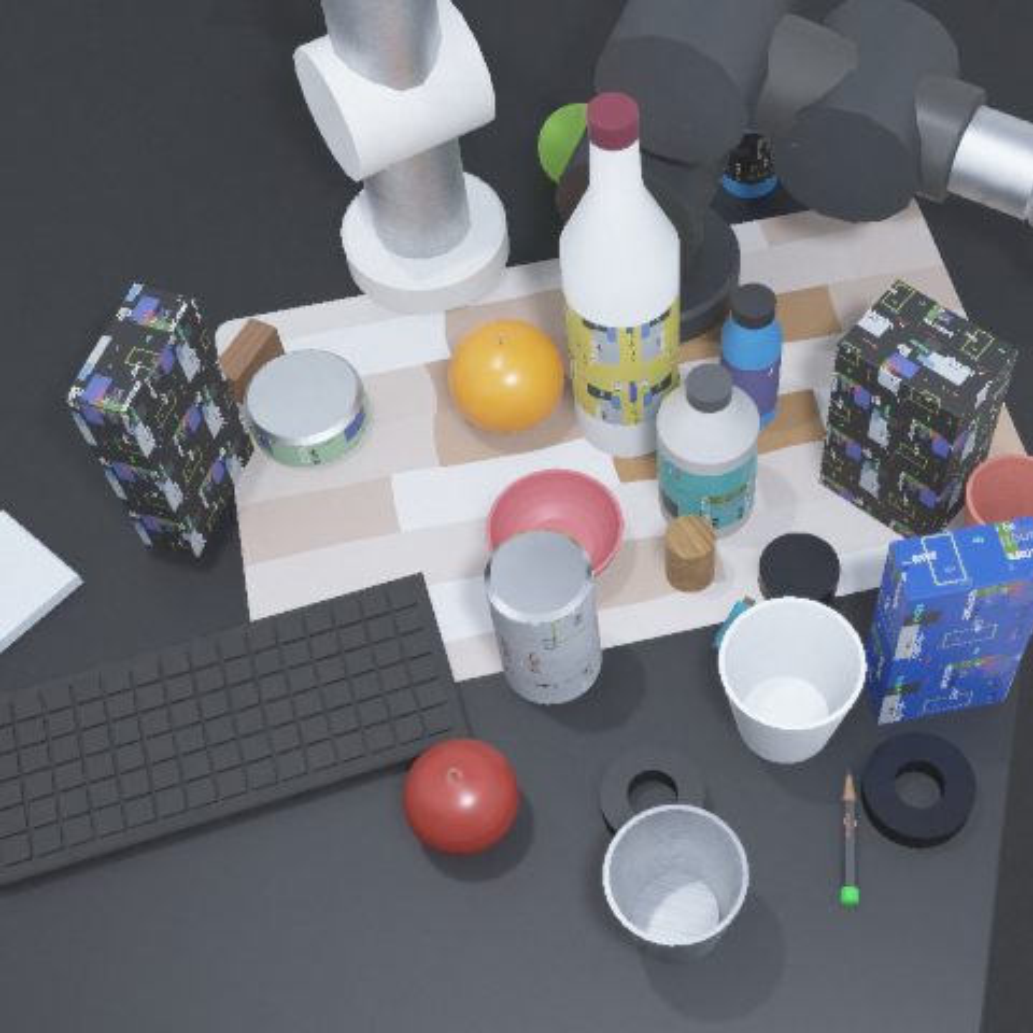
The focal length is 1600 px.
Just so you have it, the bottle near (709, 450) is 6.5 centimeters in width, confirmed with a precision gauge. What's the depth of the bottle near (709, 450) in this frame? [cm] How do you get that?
Actual size = 6.5 cm (as stated)
Endpoints: (657, 451), (756, 451)
Apparent size = 756 - 657 = 99 px
Distance from the camera = focal length * actual size / apparent size = 1600 * 6.5 / 99 = 105.1 cm
